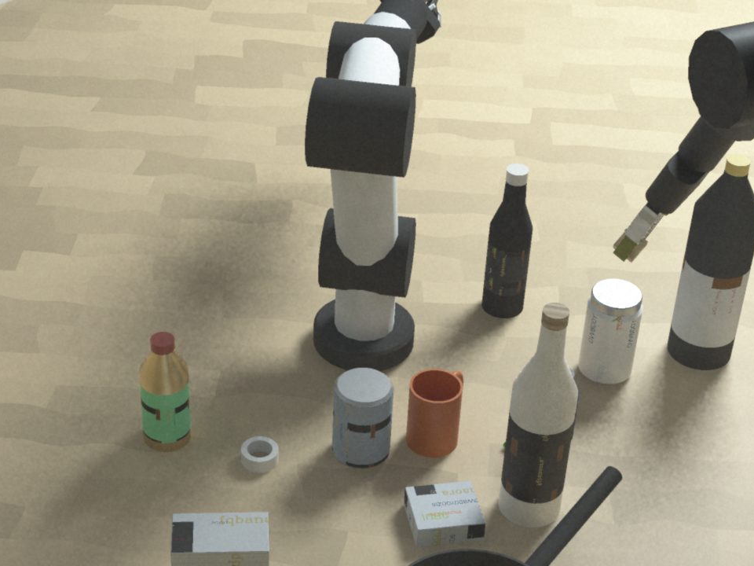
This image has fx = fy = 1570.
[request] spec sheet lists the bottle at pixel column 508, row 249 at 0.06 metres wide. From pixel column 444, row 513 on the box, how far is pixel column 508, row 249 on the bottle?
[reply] 0.47 metres
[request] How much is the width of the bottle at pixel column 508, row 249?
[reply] 0.06 metres
